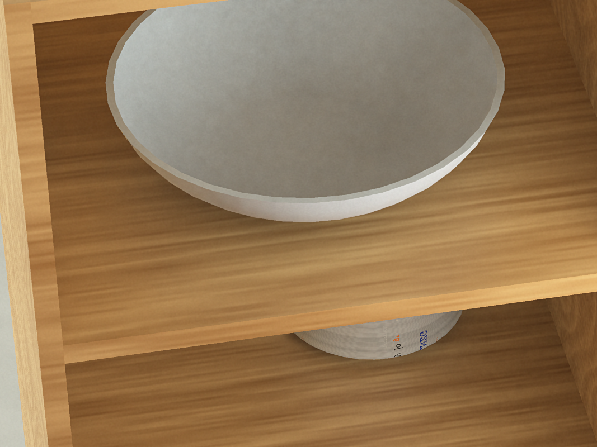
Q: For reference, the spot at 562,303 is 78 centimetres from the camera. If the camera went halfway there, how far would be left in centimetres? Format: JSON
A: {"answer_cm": 39}
